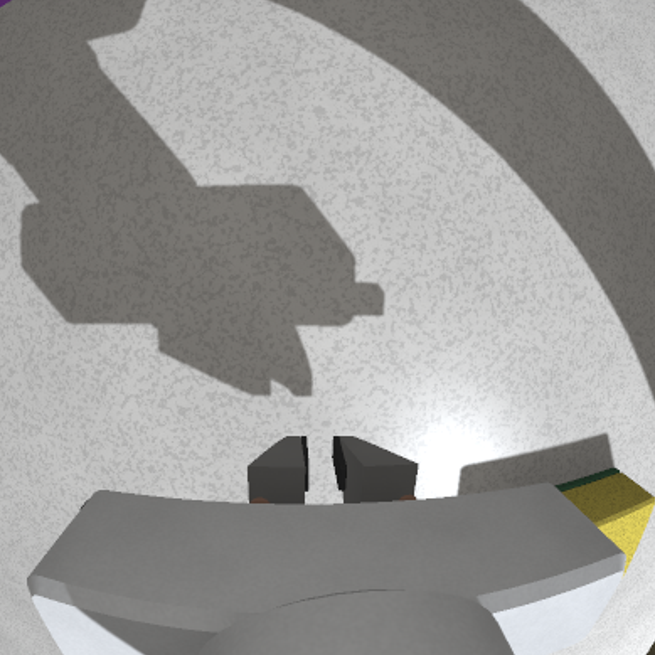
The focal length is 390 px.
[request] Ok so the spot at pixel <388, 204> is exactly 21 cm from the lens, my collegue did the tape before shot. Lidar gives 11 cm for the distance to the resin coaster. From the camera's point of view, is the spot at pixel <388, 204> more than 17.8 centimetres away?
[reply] Yes
